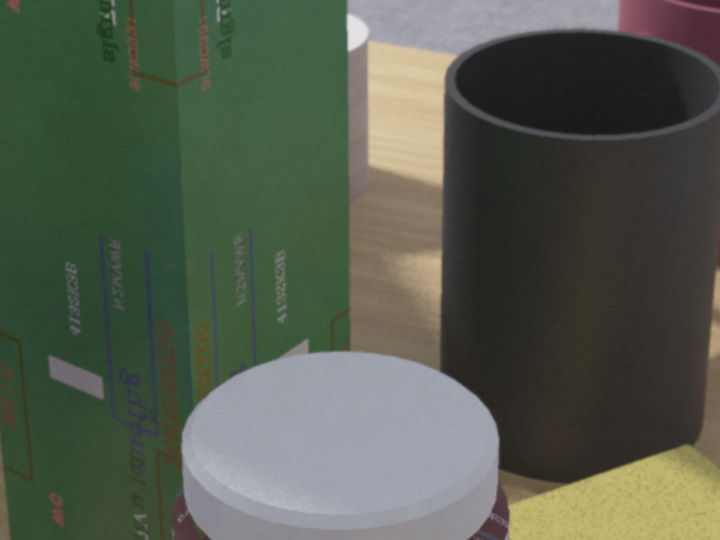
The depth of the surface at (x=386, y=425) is 406 mm.
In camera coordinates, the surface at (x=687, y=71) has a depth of 601 mm.
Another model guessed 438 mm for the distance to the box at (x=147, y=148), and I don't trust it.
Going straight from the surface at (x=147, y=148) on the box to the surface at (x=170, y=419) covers 73 mm.
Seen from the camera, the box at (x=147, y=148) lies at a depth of 465 mm.
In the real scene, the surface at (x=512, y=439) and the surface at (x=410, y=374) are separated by 181 mm, point to point.
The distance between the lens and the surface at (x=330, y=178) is 512 mm.
